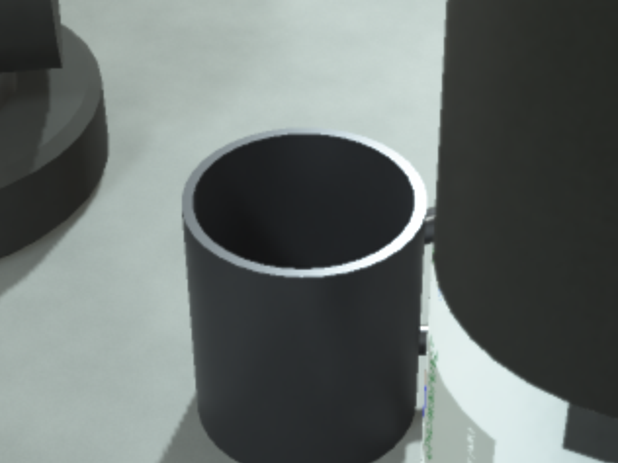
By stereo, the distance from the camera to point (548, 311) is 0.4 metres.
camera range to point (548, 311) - 0.4 metres
